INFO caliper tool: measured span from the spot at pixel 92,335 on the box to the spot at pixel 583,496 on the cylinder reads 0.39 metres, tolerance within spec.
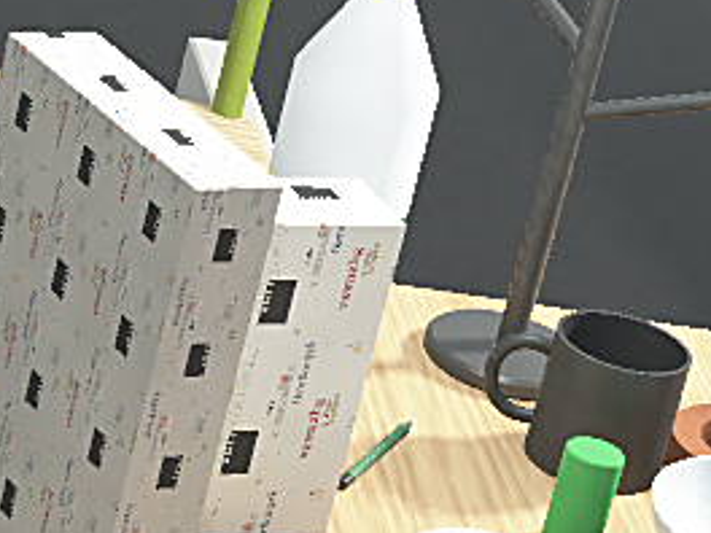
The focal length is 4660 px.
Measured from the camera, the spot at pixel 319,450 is 2.76 metres away.
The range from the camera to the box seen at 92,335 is 2.58 metres.
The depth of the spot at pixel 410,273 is 5.27 metres.
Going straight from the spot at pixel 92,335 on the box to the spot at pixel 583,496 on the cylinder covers 0.39 metres.
